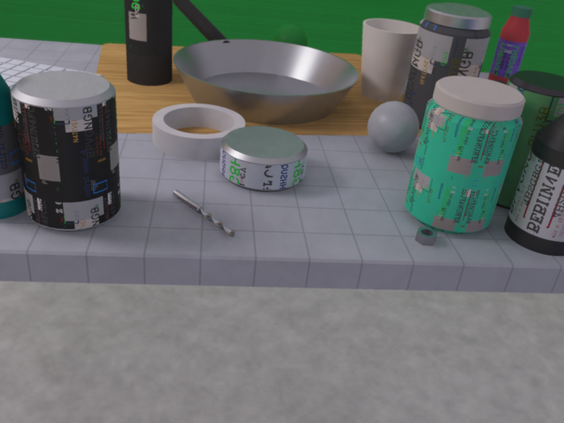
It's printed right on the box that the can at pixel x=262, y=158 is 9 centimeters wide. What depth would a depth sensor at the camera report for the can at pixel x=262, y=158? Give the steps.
Real size ≈ 9.0 cm, as given
Edges: (220, 154), (305, 163)
Apparent size = √((305 - 220)² + (163 - 154)²) = 85 px
Focal length ≈ 580 px
Depth = focal length · real size / apparent size = 580 · 9.0 / 85 = 61.4 cm
